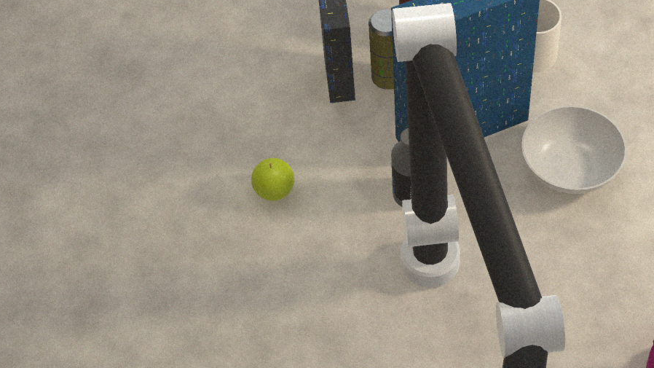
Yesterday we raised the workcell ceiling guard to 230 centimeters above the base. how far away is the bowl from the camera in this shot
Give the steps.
True size ~ 15.2 cm
Opposite edges: (522, 149), (626, 149)
Apparent size = 626 - 522 = 104 px
Focal length ~ 1310 px
Depth = focal length * true size / apparent size = 1310 * 15.2 / 104 = 191.5 cm
